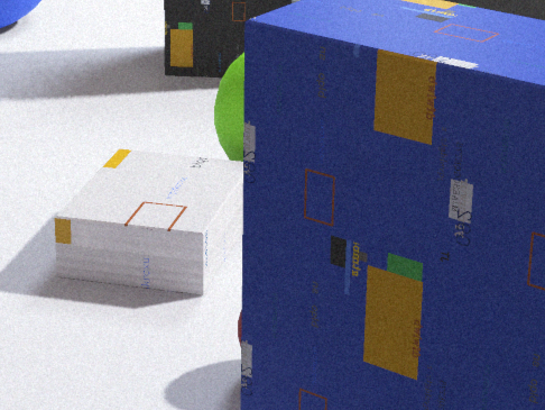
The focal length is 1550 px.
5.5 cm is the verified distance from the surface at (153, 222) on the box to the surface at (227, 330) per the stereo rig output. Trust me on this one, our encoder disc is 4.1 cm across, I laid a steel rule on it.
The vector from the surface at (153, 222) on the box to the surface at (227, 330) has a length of 5.5 cm.
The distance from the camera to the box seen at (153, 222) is 60.3 cm.
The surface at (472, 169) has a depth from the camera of 40.6 cm.
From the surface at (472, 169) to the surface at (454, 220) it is 1.6 cm.
